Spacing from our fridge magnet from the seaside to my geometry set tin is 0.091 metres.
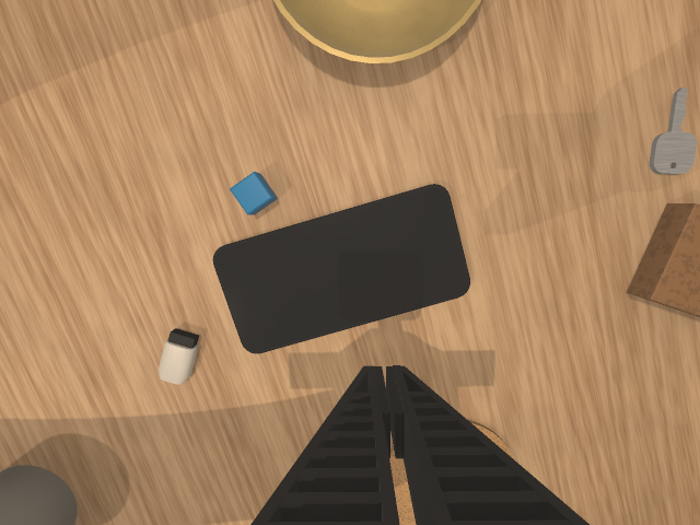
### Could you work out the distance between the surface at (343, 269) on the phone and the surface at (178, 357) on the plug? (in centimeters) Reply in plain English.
Around 12.4cm.

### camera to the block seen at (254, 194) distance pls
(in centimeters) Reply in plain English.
Approximately 21.2cm.

